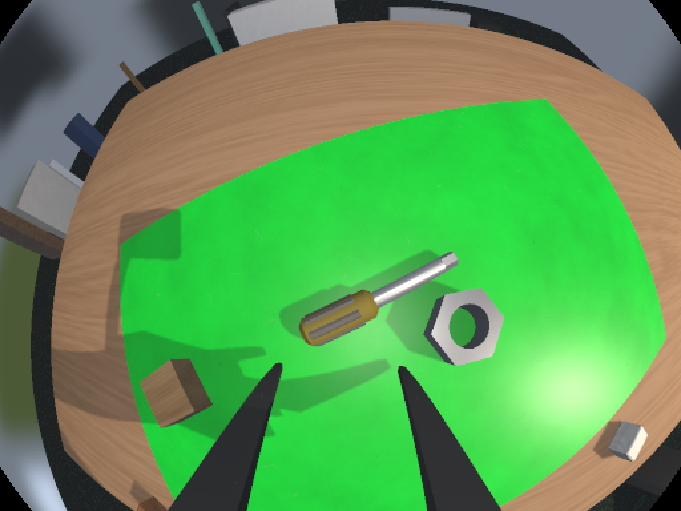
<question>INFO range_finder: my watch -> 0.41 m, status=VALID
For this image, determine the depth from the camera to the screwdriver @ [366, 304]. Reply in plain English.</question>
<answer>The distance between the lens and the screwdriver @ [366, 304] is 0.13 m.</answer>
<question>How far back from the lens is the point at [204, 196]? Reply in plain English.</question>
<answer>In camera coordinates, the point at [204, 196] has a depth of 0.19 m.</answer>
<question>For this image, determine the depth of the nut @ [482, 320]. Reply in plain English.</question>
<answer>The range from the camera to the nut @ [482, 320] is 0.12 m.</answer>
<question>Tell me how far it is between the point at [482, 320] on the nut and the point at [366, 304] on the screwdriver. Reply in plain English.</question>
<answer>The 3D distance between the point at [482, 320] on the nut and the point at [366, 304] on the screwdriver comes to 0.07 m.</answer>
